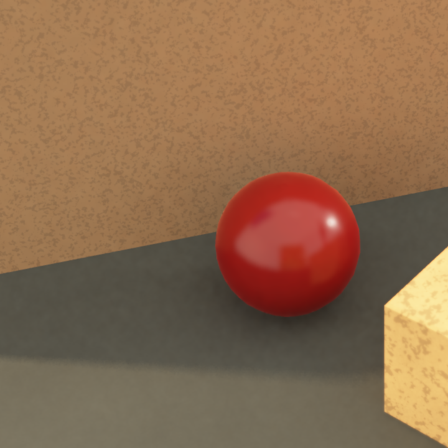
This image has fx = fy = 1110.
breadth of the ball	4.1 cm
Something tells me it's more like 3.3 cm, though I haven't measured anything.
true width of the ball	4.1 cm
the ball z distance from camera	30.7 cm
